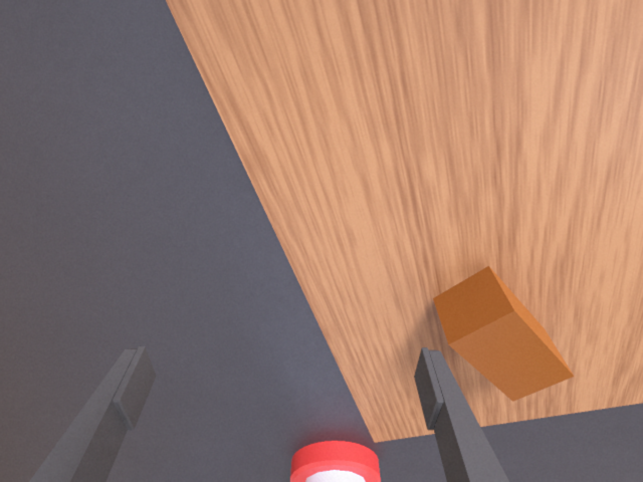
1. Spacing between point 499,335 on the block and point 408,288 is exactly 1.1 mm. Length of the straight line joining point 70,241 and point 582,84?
Somewhere around 285 mm.
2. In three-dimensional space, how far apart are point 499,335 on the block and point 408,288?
Roughly 59 mm. The 1.1 mm figure must have the wrong number or unit.
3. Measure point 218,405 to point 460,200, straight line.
My estimate is 265 mm.
